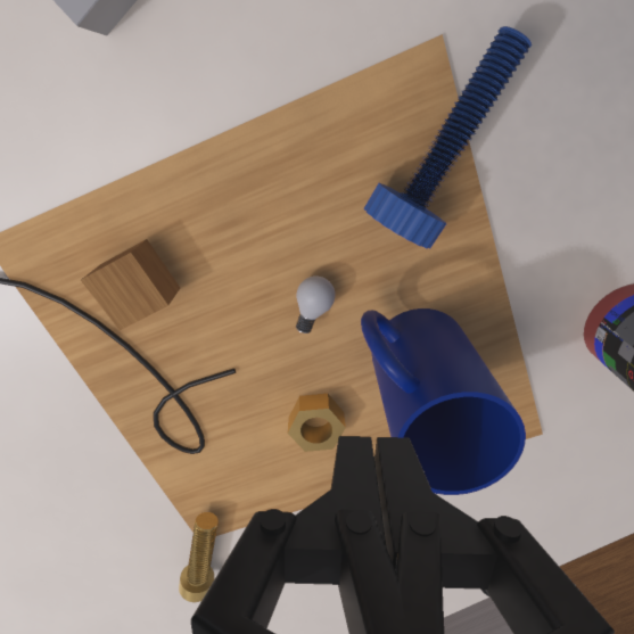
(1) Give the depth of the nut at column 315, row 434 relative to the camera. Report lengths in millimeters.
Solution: 372mm
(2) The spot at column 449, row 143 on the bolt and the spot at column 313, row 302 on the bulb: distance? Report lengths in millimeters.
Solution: 124mm
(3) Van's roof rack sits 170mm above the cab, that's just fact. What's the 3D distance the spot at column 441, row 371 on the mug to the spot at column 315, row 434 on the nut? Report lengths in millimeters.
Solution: 145mm
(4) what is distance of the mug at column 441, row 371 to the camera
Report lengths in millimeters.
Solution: 261mm
